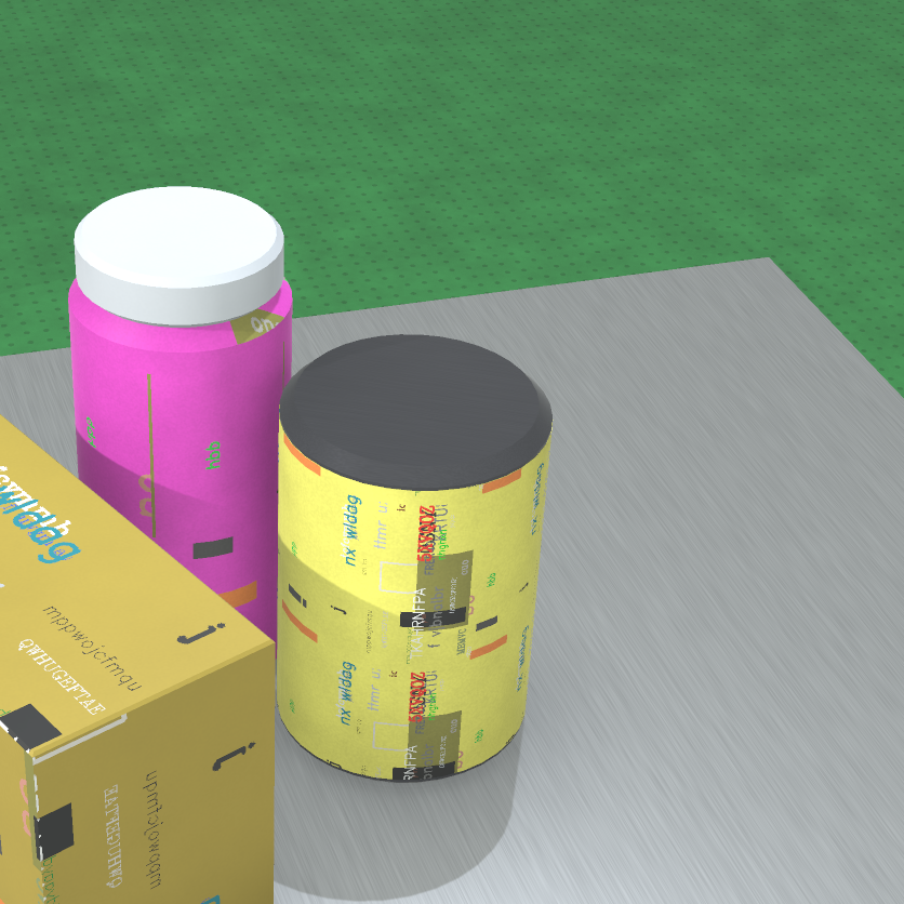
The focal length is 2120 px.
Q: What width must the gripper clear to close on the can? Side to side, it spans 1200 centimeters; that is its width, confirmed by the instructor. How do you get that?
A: 1200 centimeters can't be right, so I'll go by the picture.
Depth ≈ 58.4 cm
Edges: (278, 556), (538, 560)
Size in the image = √((538 − 278)² + (560 − 556)²) = 260 px
Actual size = depth × size in the image / focal length = 58.4 × 260 / 2120 = 7.2 cm
